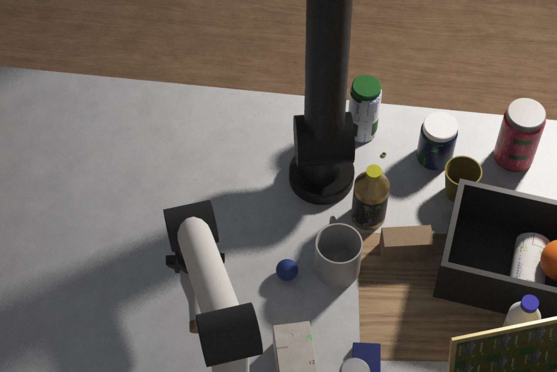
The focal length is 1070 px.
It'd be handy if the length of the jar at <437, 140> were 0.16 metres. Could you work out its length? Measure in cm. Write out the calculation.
Depth ≈ 218.3 cm
Opposite edges: (431, 169), (443, 112)
Apparent size = √((443 − 431)² + (169 − 112)²) = 58 px
True size = depth × apparent size ÷ focal length = 218.3 × 58 ÷ 1070 = 11.8 cm
